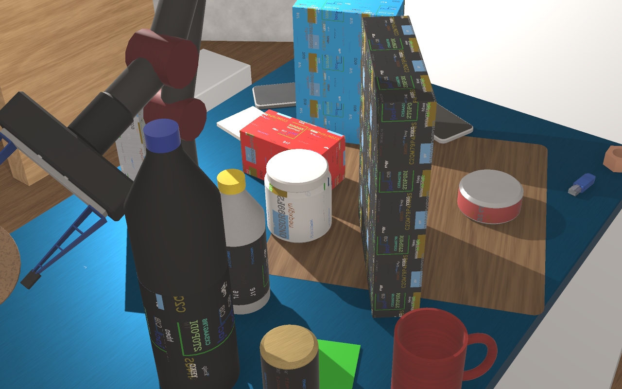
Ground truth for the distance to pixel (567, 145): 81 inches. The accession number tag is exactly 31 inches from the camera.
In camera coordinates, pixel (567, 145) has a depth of 81 inches.
